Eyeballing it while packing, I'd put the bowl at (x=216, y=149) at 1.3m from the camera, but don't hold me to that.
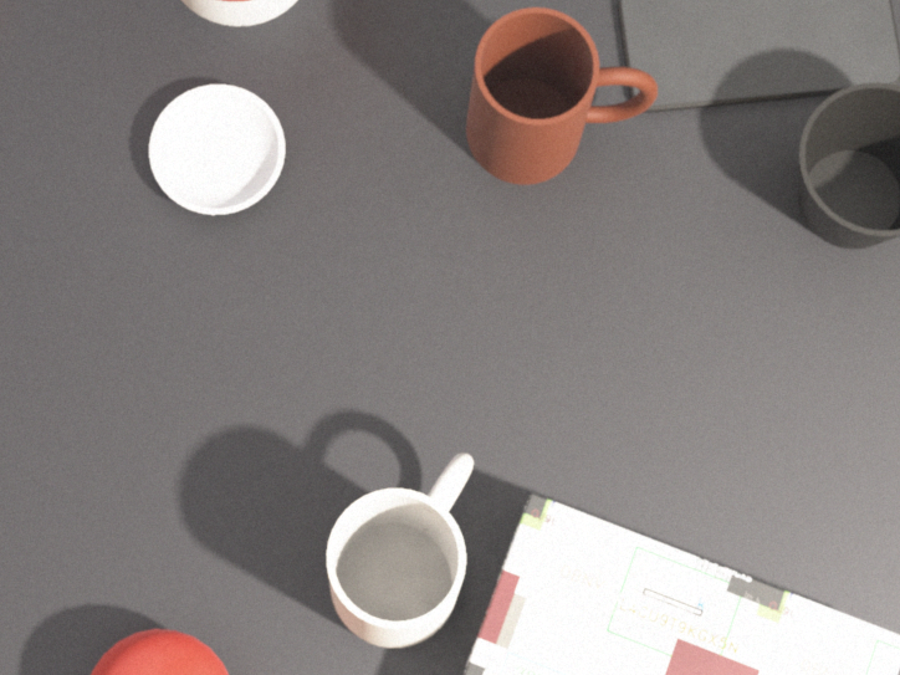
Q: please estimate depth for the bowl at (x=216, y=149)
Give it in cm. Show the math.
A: True size: about 7.6 cm
Edges: (151, 149), (284, 149)
Size in pixels = 284 - 151 = 133 px
Focal length: about 2340 px
Distance from the camera = focal length * true size / size in pixels = 2340 * 7.6 / 133 = 133.7 cm
